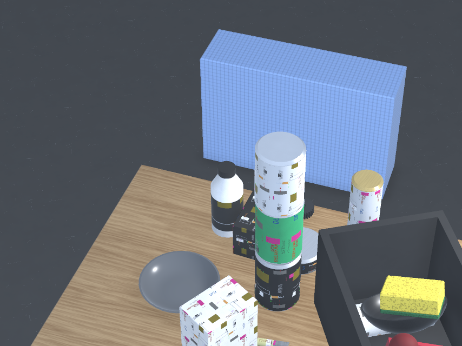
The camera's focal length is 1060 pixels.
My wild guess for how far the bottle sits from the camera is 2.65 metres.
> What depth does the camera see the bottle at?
1.78 metres
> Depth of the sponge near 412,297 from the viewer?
1.53 metres
